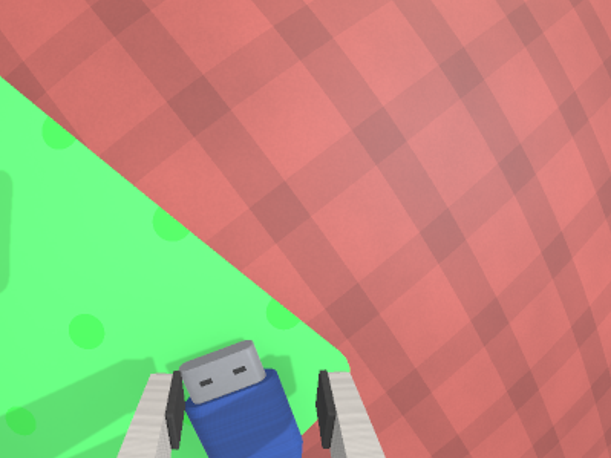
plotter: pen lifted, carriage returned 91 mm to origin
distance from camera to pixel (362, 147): 123 mm
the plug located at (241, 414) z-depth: 112 mm
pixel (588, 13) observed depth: 139 mm
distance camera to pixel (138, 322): 113 mm
